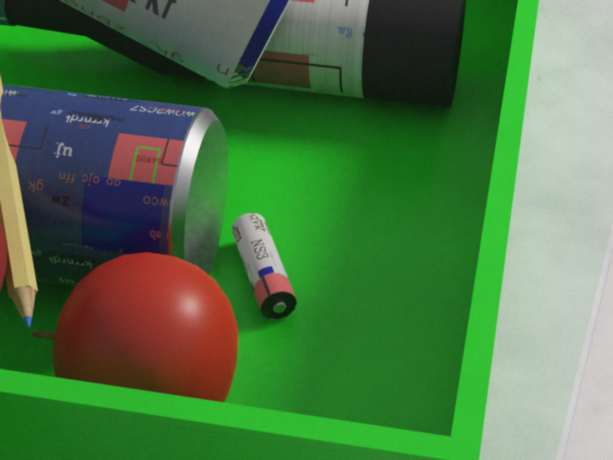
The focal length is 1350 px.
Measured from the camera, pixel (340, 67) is 0.61 m away.
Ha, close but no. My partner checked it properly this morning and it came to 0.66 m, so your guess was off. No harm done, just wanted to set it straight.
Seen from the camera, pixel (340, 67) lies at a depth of 0.66 m.
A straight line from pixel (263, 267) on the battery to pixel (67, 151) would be 0.1 m long.
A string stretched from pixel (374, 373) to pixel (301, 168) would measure 0.14 m.
